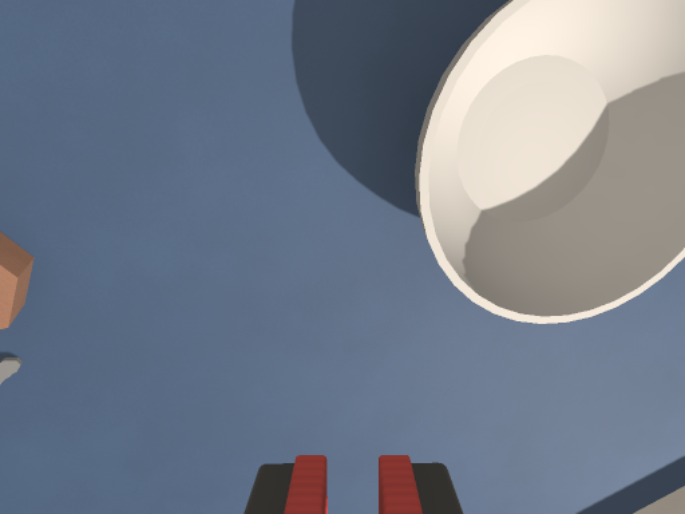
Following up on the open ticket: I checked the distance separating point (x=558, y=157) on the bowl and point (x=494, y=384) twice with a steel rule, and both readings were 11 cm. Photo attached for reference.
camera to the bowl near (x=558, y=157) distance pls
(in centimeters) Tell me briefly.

21 centimetres from the camera.

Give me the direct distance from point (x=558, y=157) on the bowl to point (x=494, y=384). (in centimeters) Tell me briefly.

According to the information above, 11 centimetres.

